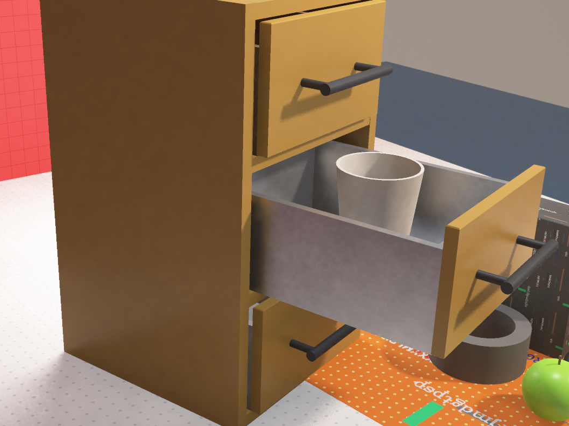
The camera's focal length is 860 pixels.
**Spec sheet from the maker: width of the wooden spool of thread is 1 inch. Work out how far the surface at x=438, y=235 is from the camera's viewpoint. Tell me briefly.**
35 inches.

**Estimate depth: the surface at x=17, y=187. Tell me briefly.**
Somewhere near 57.5 inches.

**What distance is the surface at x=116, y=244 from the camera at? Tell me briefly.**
Roughly 34.3 inches from the viewpoint.

